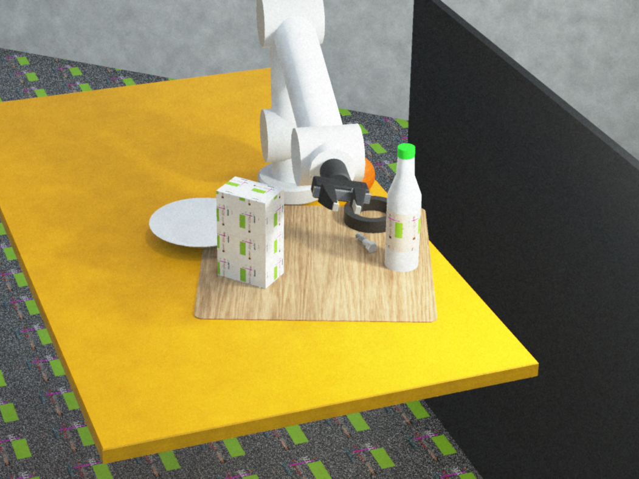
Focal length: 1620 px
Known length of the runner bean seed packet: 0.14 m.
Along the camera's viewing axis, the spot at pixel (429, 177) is 3.84 m out.
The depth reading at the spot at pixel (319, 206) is 3.09 m.
